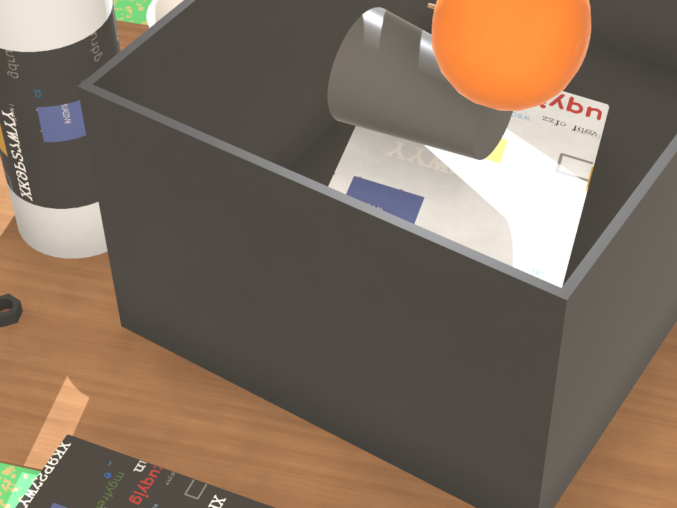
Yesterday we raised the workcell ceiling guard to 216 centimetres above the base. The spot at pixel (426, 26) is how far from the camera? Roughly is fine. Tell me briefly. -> It's about 100 centimetres away.
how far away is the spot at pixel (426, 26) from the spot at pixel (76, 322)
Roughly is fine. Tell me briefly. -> My estimate is 34 centimetres.
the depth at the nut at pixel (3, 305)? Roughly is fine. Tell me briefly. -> Approximately 82 centimetres.
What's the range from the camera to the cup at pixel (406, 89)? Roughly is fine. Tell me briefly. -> About 79 centimetres.
